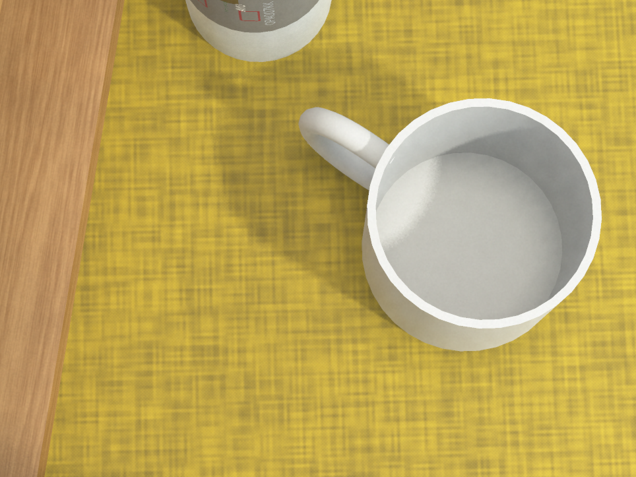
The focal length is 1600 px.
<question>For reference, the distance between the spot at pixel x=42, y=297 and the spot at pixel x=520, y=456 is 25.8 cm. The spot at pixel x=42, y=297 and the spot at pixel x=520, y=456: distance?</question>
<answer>It's 25.8 cm.</answer>
